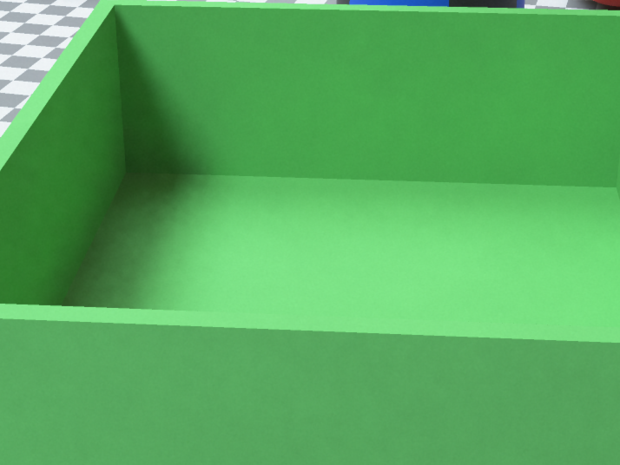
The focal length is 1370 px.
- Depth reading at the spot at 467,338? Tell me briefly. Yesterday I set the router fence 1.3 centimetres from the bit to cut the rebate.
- The range from the camera to the spot at 467,338 is 25.5 centimetres.
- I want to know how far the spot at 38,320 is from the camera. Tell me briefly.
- The spot at 38,320 sits 26 centimetres from the camera.
